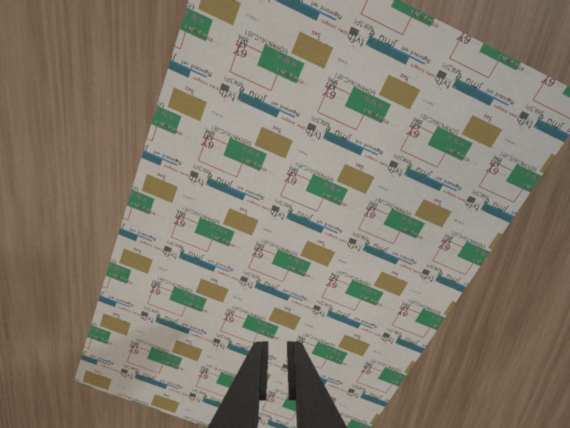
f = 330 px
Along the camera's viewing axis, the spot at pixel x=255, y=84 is 17.5 centimeters out.
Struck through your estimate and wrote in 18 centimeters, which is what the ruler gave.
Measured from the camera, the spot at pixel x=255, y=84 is 18 centimeters away.
